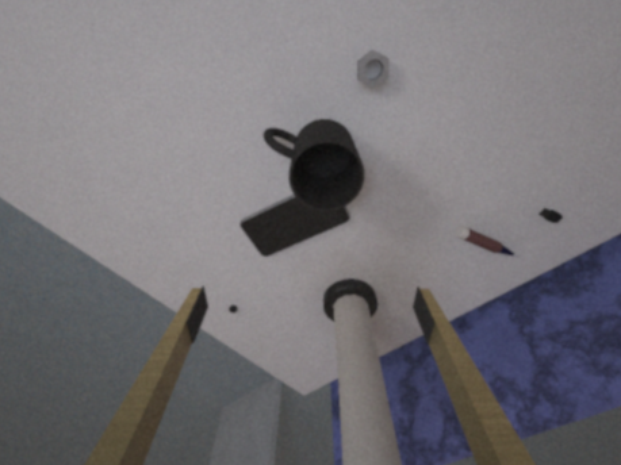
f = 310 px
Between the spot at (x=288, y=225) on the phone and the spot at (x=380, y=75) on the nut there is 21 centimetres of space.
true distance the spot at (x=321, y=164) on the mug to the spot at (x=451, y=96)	16.1 centimetres
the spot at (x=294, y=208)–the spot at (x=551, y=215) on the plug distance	33.8 centimetres
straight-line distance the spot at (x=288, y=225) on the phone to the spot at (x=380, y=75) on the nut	21 centimetres
